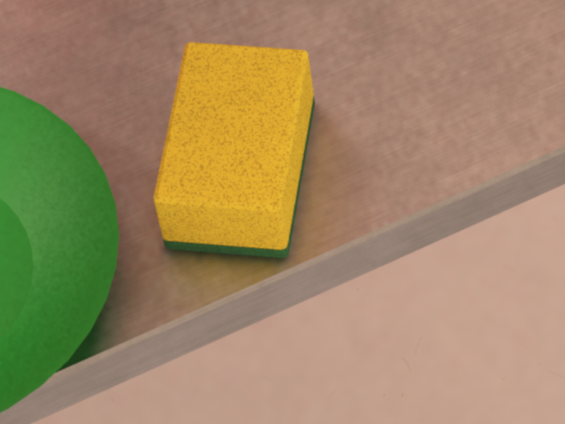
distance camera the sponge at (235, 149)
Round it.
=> Around 125 centimeters.
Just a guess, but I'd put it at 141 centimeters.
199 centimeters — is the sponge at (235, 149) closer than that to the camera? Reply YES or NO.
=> YES.
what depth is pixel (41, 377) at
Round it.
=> It's about 122 centimeters away.
